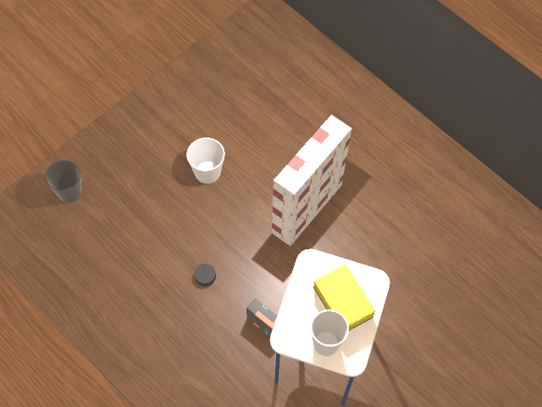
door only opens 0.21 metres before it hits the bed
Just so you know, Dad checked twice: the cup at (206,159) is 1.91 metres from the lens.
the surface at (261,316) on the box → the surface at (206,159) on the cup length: 0.38 metres
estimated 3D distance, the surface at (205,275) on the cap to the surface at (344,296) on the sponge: 0.39 metres
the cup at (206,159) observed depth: 1.91 metres
